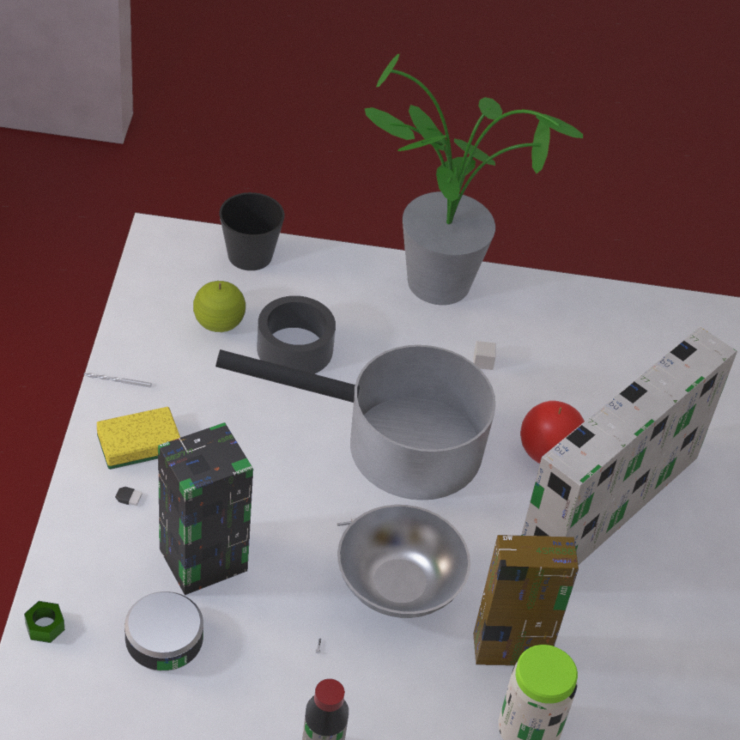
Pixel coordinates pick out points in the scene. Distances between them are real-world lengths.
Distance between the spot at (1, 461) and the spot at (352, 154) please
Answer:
1.09m
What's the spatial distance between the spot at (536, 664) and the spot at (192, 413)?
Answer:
0.58m
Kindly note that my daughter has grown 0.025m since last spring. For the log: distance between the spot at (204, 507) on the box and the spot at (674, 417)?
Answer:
0.54m
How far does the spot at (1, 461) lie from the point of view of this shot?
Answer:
2.81m
